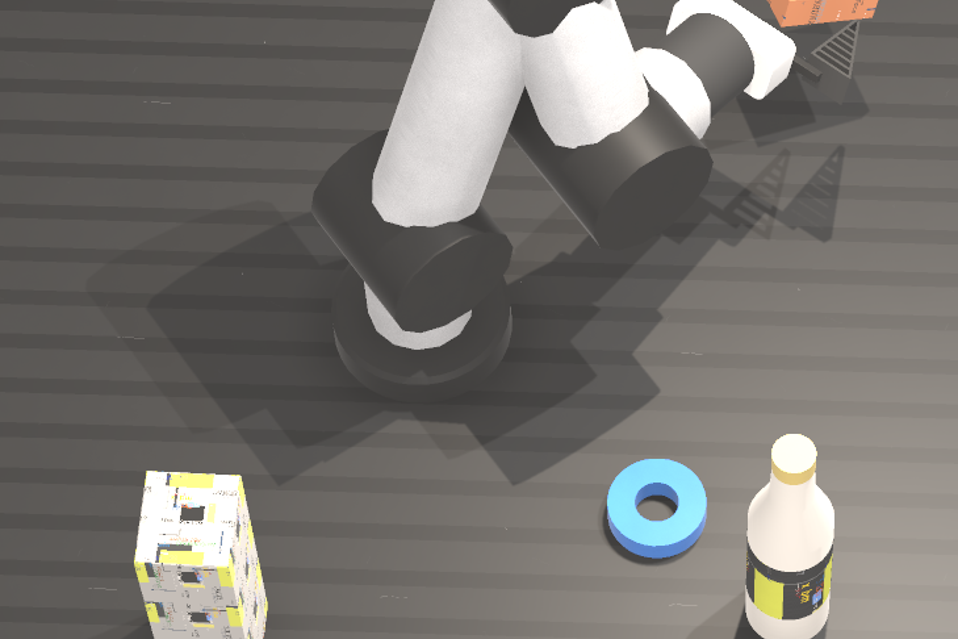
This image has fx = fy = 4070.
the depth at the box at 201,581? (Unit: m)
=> 2.73 meters.
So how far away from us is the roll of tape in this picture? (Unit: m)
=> 2.95 meters.
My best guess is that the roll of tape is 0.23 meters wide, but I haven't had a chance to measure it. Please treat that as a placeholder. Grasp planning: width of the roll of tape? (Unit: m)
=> 0.07 meters.
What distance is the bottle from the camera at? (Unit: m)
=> 2.78 meters.
